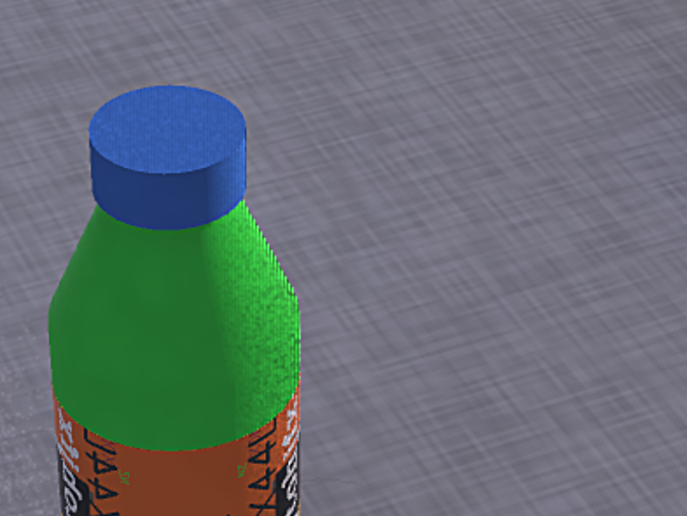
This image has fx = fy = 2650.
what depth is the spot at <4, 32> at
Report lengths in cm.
The camera is separated from the spot at <4, 32> by 80.7 cm.
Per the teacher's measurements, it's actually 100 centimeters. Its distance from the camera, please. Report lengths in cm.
The distance from the camera to the spot at <4, 32> is 100 cm.
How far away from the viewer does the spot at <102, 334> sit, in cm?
In camera coordinates, the spot at <102, 334> has a depth of 63.4 cm.
